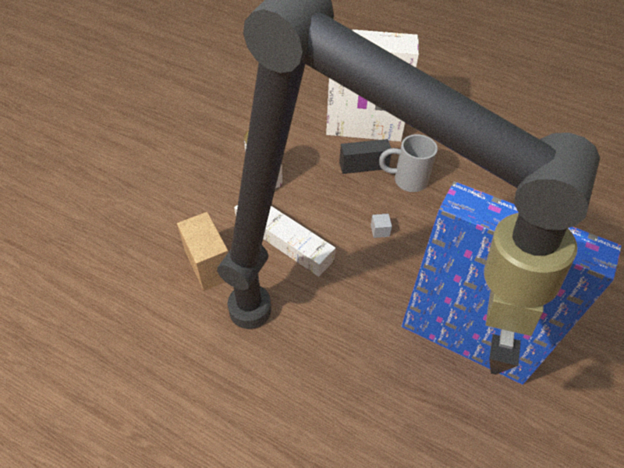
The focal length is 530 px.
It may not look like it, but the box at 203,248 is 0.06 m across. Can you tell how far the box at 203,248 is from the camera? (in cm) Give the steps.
True size = 6.0 cm (your figure)
Opposite edges: (189, 258), (223, 241)
Size in the image = √((223 - 189)² + (258 - 241)²) = 38 px
Depth = focal length · true size / size in the image = 530 · 6.0 / 38 = 83.7 cm
